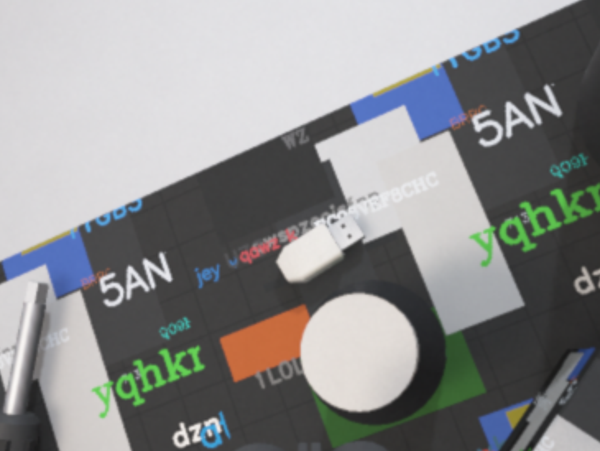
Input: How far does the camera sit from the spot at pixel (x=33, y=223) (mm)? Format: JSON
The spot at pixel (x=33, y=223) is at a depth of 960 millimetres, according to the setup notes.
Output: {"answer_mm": 960}
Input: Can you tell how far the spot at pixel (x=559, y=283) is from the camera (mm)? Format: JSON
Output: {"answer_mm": 249}
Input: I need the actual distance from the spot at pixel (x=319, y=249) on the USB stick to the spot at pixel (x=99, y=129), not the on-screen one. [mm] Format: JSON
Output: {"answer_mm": 773}
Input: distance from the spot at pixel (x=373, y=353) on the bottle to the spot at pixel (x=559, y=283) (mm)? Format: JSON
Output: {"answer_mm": 124}
